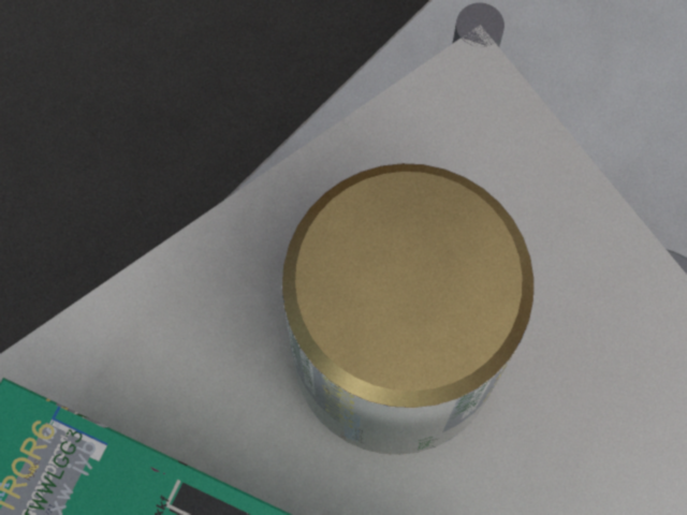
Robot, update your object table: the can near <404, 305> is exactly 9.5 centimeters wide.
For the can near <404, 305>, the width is 9.5 centimeters.
